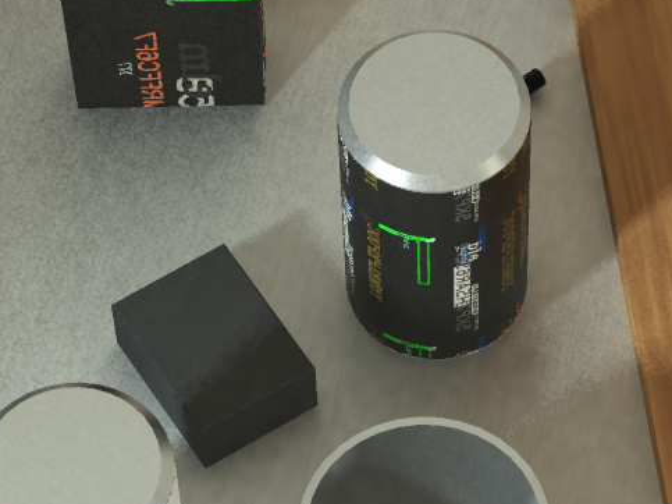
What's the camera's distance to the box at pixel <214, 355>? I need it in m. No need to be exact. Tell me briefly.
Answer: About 1.4 m.
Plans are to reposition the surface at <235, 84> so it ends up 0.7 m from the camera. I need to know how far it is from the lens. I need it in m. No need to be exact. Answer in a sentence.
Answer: I'd estimate 1.4 m.
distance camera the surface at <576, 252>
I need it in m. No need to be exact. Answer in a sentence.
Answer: I'd estimate 1.4 m.
